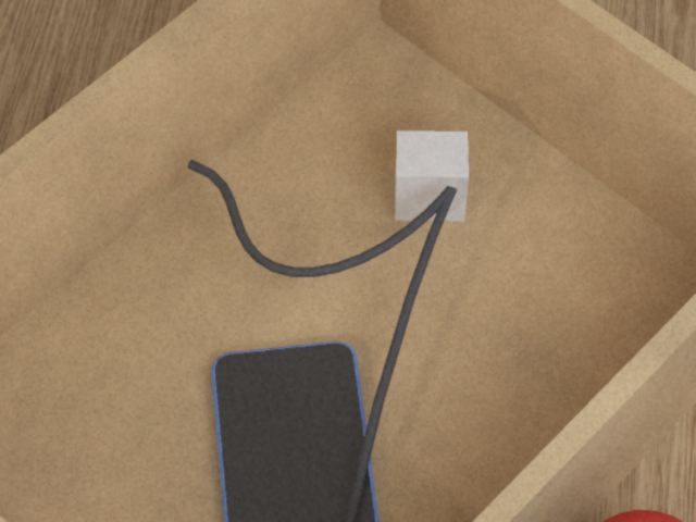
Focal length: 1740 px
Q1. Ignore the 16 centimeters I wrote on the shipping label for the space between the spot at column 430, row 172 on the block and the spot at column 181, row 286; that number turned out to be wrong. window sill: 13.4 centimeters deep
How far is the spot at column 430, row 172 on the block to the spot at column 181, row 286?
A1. 14.6 centimeters

